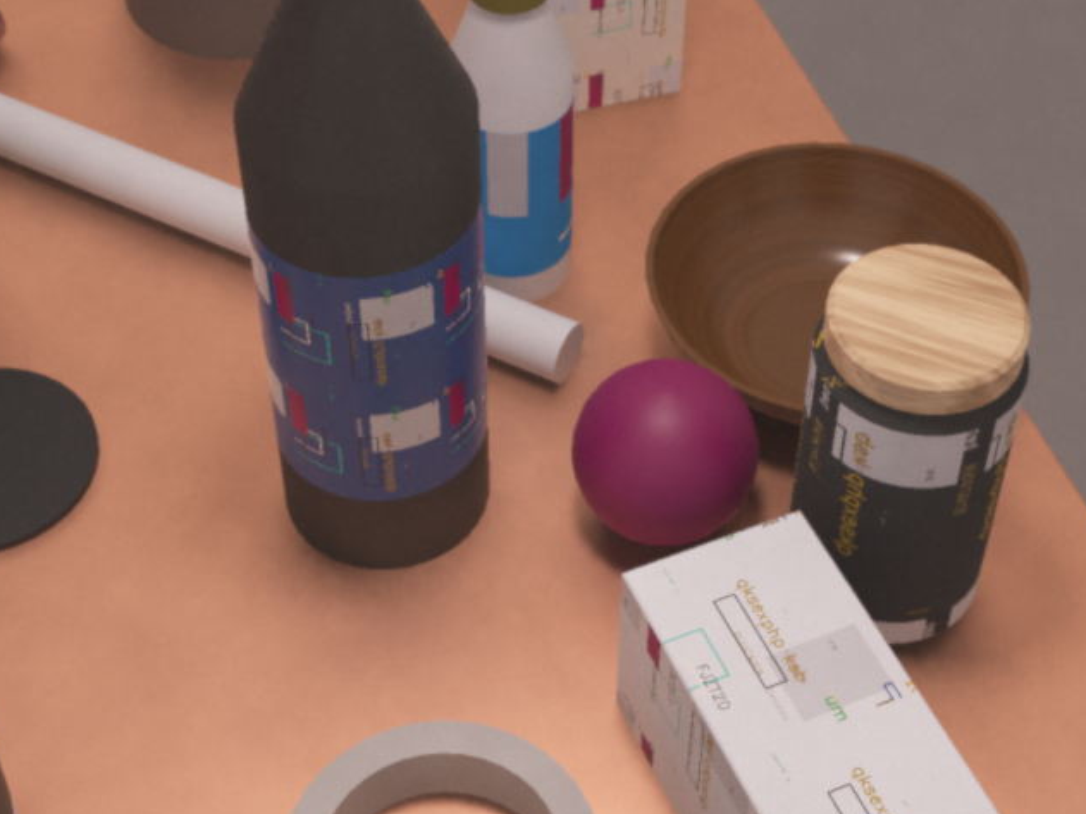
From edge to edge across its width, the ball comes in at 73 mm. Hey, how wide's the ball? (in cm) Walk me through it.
Physical size ≈ 7.3 cm (given)
No estimate is needed, so the answer is 7.3 cm.
